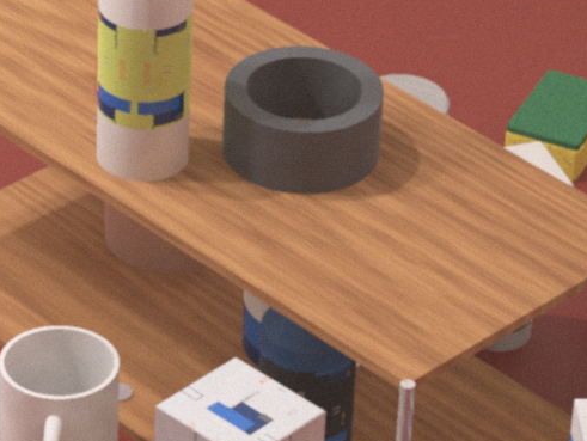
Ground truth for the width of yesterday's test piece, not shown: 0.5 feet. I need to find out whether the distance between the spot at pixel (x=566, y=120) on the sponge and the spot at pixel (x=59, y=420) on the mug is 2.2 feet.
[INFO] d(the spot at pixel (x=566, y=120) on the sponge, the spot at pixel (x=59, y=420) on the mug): 1.9 feet
